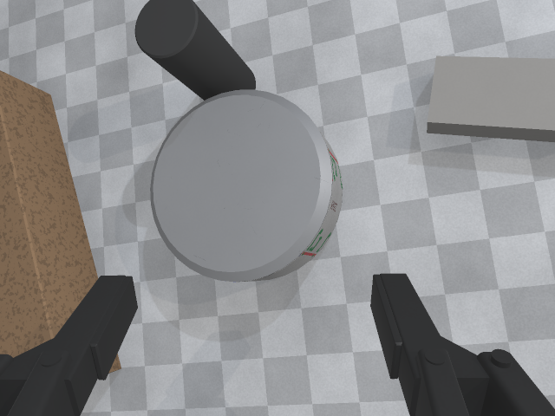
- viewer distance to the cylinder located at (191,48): 18 centimeters.
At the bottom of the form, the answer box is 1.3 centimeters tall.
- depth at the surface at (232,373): 22 centimeters.
